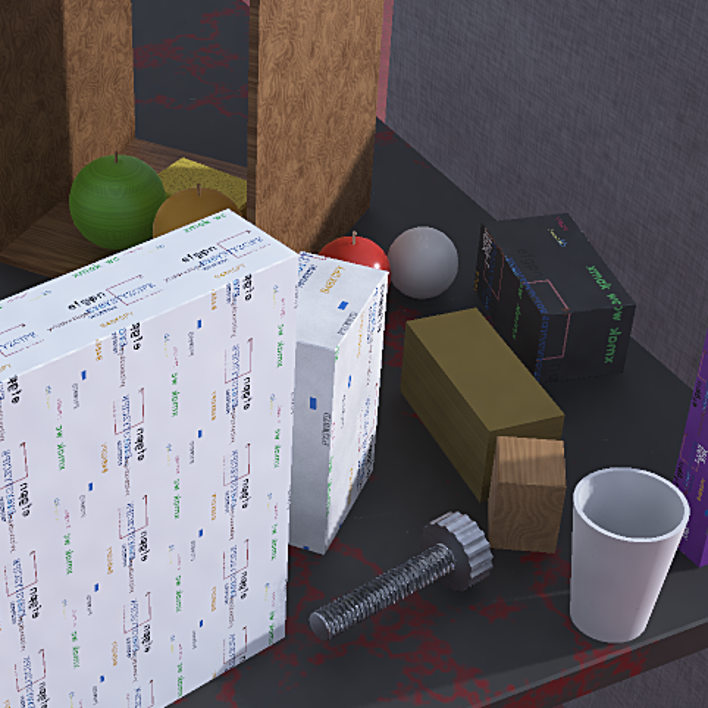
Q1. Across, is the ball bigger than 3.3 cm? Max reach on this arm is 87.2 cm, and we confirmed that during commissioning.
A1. yes

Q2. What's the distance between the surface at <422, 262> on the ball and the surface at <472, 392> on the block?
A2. 19.4 cm

